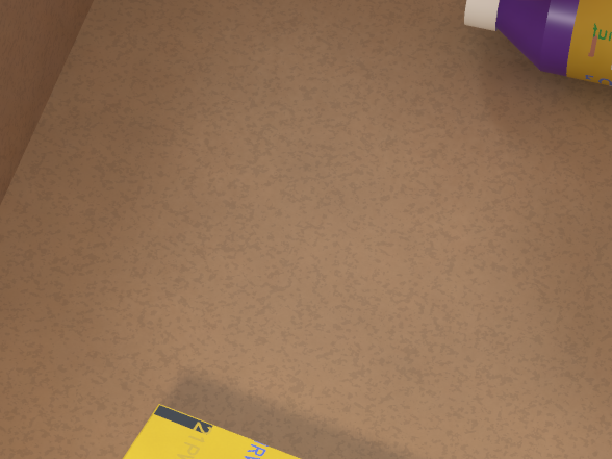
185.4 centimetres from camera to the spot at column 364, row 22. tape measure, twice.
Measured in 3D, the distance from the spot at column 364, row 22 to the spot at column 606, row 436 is 32.9 centimetres.
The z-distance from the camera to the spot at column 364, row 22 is 185.4 centimetres.
